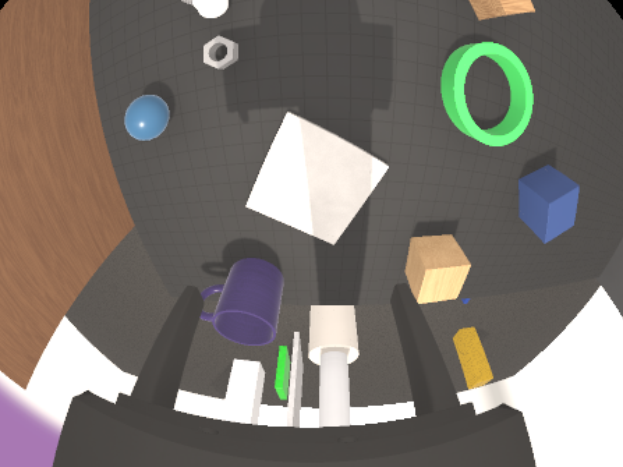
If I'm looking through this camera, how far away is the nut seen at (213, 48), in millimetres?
Approximately 146 millimeters.
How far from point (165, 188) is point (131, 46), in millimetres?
Approximately 163 millimeters.
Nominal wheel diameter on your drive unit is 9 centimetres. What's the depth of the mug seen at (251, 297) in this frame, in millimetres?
Approximately 233 millimeters.
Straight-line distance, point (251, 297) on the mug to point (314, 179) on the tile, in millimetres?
Approximately 132 millimeters.
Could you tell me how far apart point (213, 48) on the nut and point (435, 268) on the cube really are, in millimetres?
Approximately 282 millimeters.
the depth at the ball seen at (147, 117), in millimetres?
Approximately 149 millimeters.
